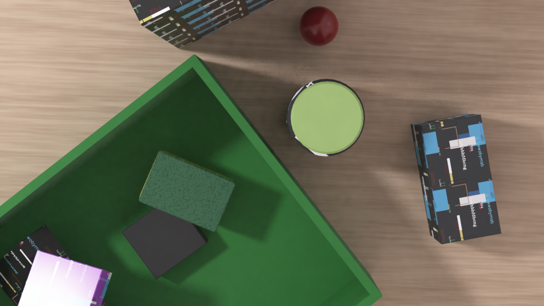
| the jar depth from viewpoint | 92 centimetres. |
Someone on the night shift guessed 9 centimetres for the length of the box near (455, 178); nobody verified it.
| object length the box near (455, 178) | 13 centimetres. |
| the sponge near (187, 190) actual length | 9 centimetres. |
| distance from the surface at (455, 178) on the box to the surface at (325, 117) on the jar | 16 centimetres. |
